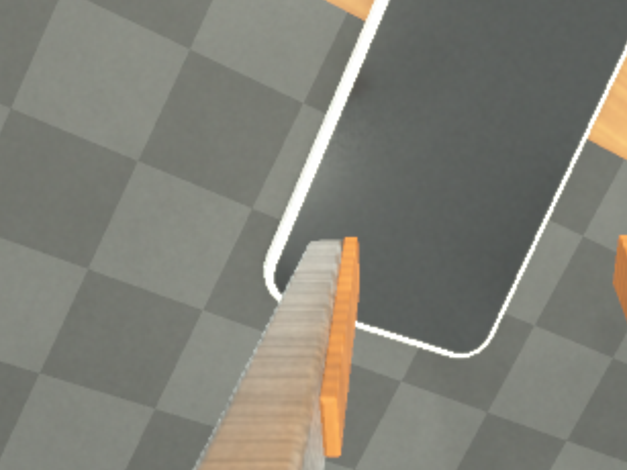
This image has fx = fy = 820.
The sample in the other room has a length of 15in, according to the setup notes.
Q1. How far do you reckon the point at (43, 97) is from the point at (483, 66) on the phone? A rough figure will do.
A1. approximately 5in

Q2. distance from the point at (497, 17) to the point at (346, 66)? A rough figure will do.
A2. approximately 2in

